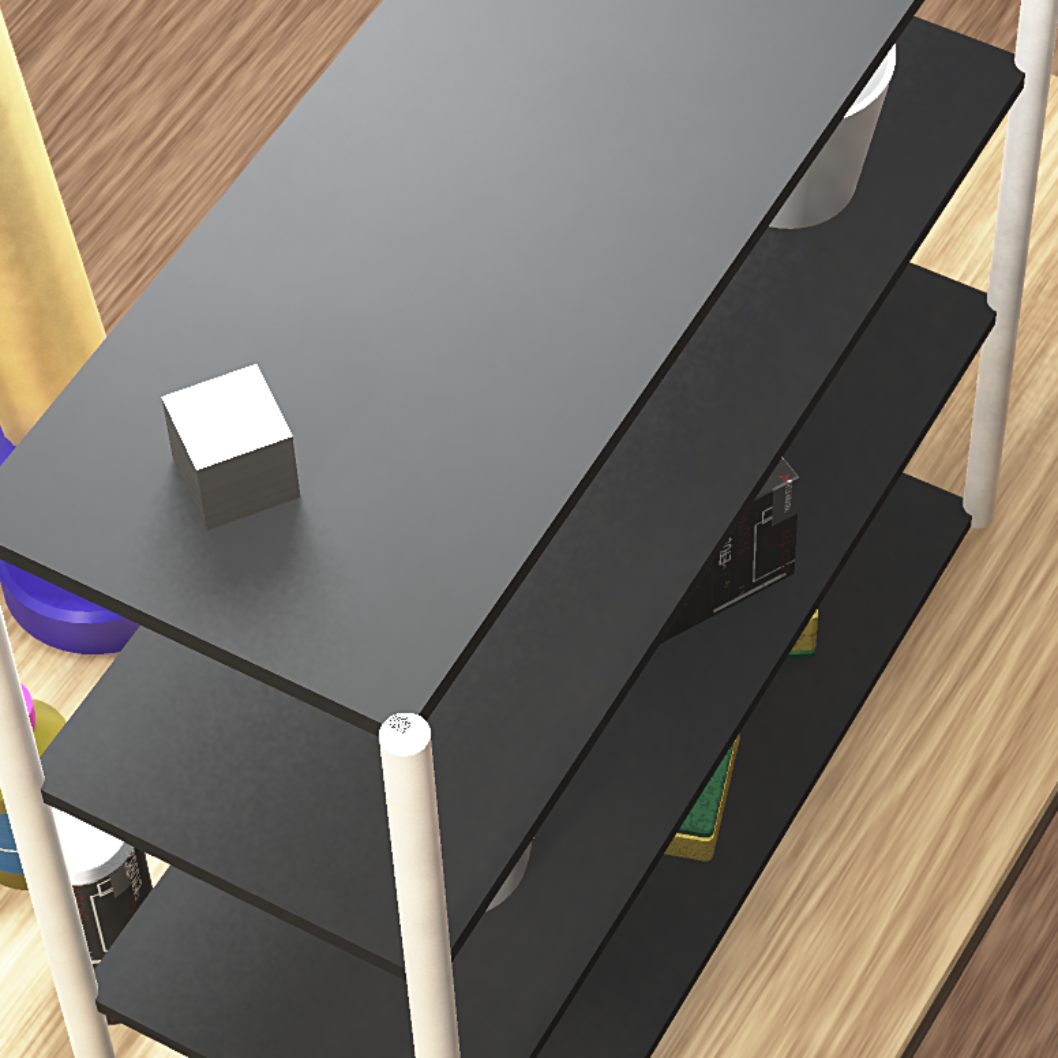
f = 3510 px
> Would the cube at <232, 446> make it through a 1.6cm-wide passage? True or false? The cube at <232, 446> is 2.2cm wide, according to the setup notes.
false
